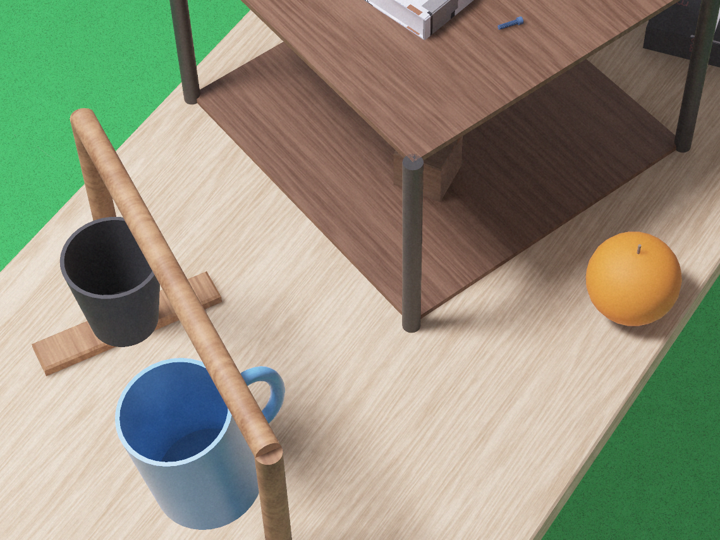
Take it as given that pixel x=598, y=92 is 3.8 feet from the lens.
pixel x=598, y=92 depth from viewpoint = 3.8 feet
